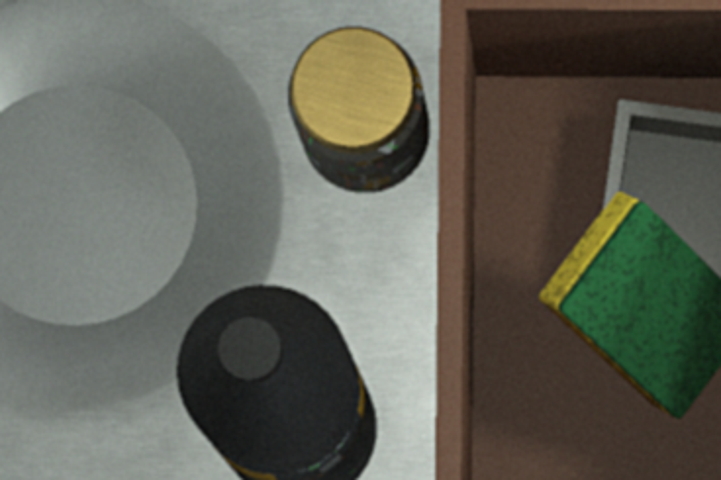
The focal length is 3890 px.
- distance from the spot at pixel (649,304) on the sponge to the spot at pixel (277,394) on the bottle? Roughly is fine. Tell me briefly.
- I'd say 26cm.
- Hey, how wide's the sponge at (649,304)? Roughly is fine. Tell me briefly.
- About 8cm across.
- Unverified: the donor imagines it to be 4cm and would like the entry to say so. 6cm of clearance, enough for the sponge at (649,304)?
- no
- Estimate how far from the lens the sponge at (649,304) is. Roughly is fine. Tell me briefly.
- I'd estimate 208cm.
